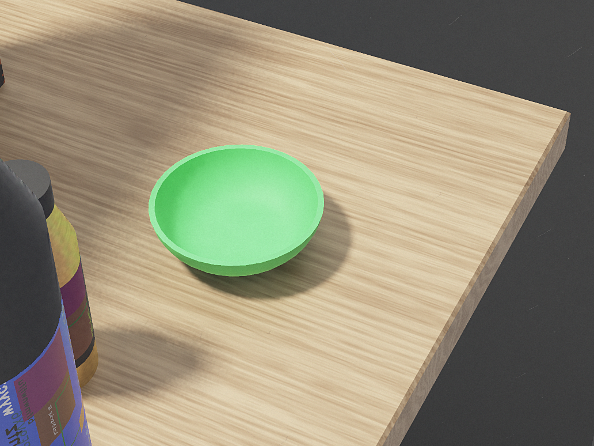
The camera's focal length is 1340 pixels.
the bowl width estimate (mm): 87
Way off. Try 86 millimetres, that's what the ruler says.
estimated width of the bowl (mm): 86
